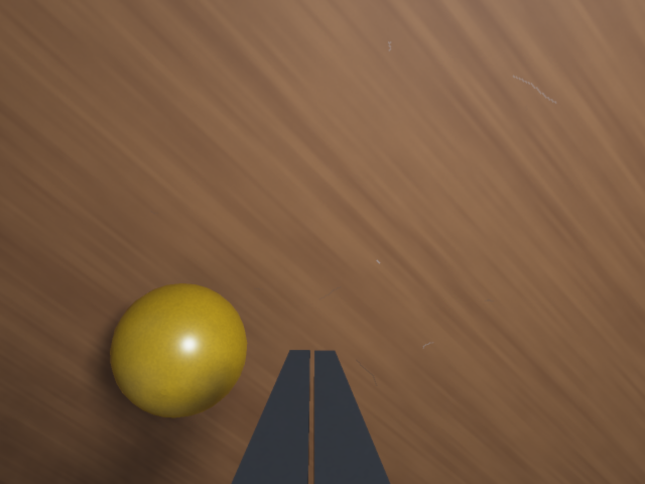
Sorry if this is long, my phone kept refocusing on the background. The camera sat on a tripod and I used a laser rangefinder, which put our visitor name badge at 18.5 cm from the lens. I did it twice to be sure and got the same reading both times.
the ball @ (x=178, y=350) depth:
13.5 cm
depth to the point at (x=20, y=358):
17.8 cm
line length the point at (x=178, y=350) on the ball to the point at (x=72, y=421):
9.2 cm
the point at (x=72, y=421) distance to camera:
19 cm
